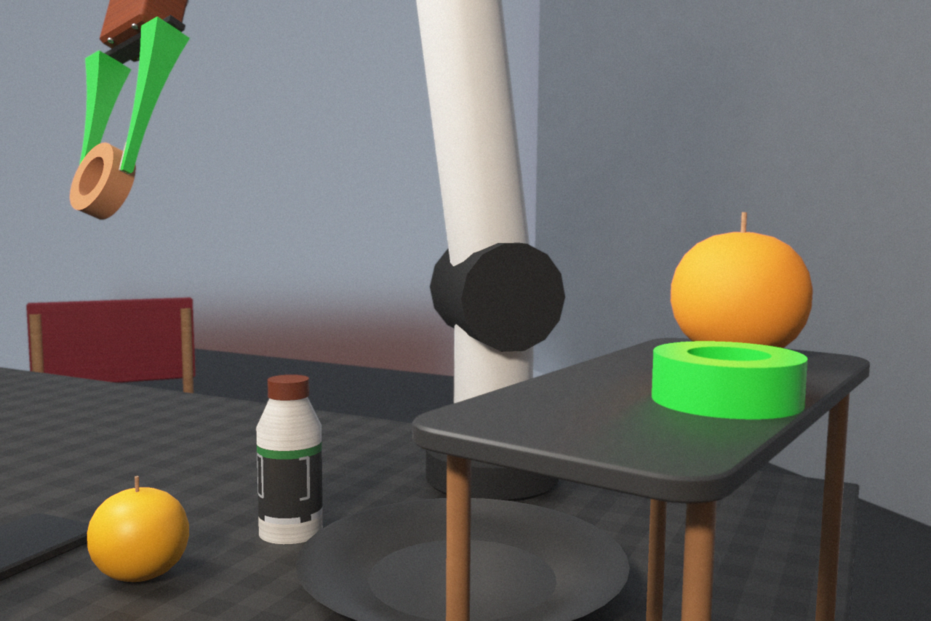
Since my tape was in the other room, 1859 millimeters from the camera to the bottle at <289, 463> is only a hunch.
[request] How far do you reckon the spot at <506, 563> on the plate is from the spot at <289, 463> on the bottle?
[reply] about 171 millimeters
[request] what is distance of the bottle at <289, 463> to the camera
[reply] about 623 millimeters
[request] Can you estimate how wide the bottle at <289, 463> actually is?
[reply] about 47 millimeters
